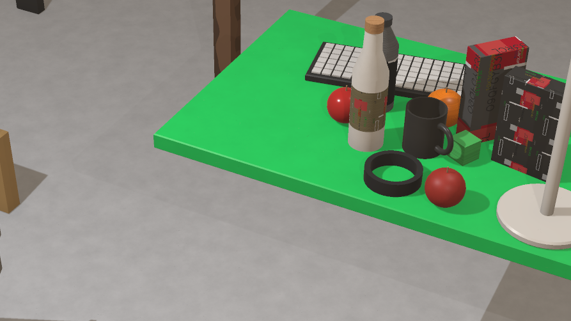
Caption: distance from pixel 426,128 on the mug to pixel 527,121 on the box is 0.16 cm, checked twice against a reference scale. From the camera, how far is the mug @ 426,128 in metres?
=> 1.74 metres
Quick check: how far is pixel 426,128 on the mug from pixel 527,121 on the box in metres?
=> Roughly 0.16 metres. The 0.16 cm figure must have the wrong number or unit.
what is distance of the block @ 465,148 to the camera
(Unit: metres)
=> 1.74 metres
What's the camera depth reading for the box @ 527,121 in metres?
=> 1.69 metres
